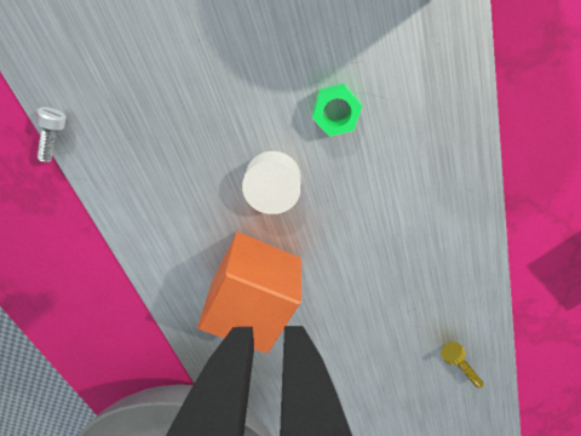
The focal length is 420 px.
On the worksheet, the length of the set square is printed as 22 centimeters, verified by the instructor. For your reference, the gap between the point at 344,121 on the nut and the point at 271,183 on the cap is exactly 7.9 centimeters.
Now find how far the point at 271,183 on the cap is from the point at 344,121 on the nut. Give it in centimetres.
7.9
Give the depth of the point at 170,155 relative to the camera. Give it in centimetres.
37
